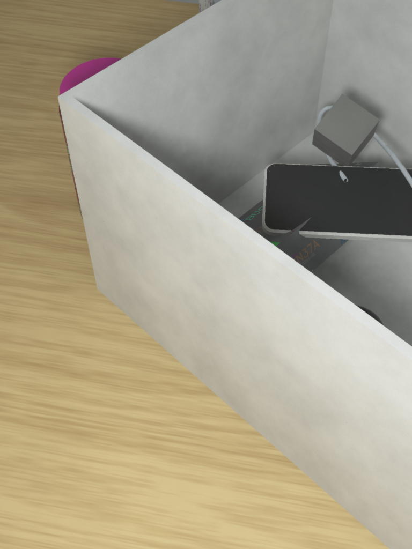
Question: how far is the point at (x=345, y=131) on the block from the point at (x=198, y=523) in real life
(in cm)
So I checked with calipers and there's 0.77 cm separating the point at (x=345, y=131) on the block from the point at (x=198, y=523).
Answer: 0.77 cm can't be right. It looks like about 32.9 cm.

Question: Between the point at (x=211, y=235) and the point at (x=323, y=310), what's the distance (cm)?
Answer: Just about 8.8 cm.

